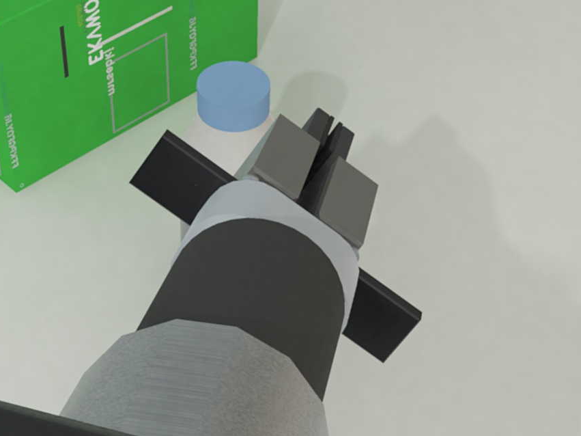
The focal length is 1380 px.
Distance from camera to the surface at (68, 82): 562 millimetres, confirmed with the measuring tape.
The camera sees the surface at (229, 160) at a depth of 481 millimetres.
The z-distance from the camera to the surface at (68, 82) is 562 millimetres.
